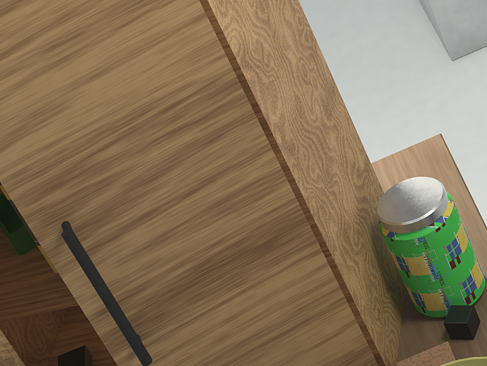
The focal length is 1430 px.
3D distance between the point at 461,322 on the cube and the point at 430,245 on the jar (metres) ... 0.09
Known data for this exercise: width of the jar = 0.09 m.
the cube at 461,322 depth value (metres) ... 1.65
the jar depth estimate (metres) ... 1.64
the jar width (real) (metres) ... 0.09
